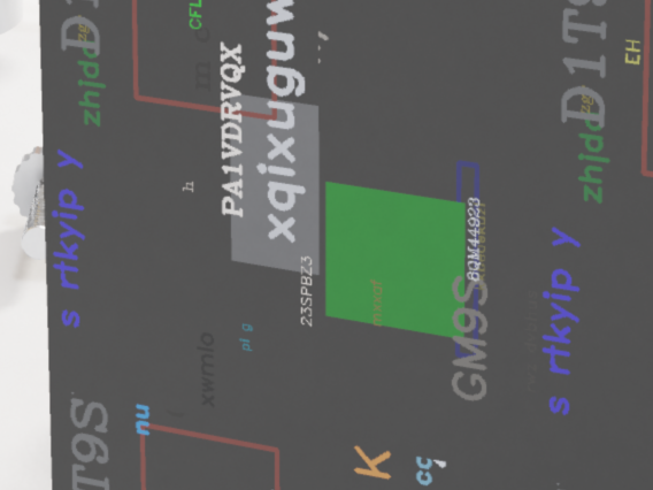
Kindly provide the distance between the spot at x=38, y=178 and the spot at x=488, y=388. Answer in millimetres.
Roughly 353 millimeters.
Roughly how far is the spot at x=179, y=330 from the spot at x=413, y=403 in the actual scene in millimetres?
Roughly 39 millimeters.
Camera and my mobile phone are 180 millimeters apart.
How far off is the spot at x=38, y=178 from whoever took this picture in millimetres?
Roughly 897 millimeters.
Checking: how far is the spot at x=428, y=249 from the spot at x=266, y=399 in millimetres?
Roughly 38 millimeters.
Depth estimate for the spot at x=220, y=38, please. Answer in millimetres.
Roughly 563 millimeters.
